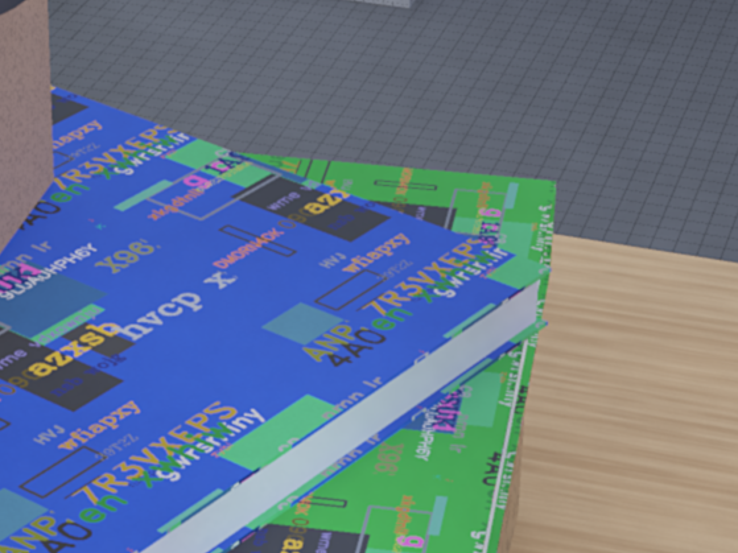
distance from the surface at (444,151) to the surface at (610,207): 21.4 cm
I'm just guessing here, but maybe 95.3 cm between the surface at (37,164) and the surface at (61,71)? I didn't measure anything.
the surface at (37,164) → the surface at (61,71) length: 252.2 cm
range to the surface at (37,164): 55.6 cm
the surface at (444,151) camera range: 289.5 cm
